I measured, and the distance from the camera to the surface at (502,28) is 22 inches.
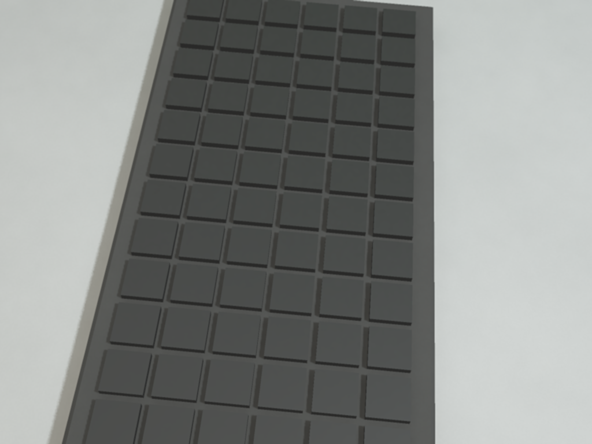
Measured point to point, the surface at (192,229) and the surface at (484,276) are 6.7 inches apart.
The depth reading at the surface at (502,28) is 22 inches.
